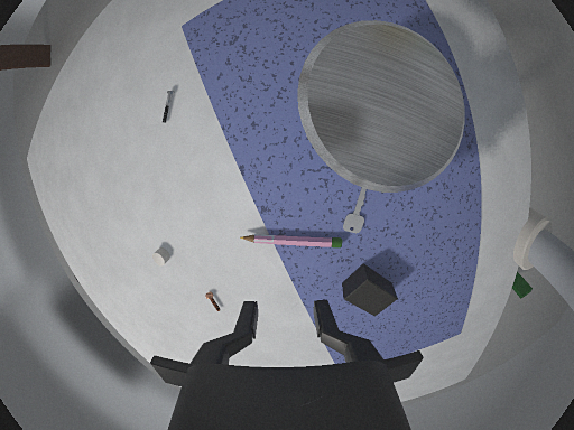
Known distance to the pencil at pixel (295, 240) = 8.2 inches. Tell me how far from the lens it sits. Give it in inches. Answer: 8.2
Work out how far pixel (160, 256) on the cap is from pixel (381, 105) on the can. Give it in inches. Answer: 11.3
